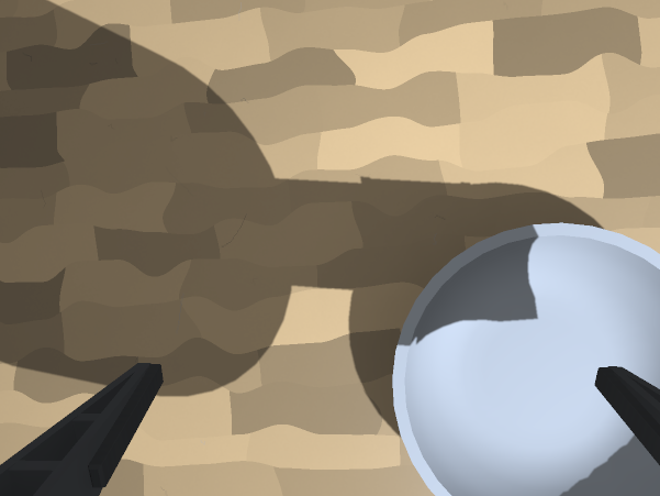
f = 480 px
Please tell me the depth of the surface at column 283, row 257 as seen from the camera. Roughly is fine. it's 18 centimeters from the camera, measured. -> 18 centimeters
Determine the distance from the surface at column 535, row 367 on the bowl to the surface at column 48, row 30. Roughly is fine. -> about 23 centimeters
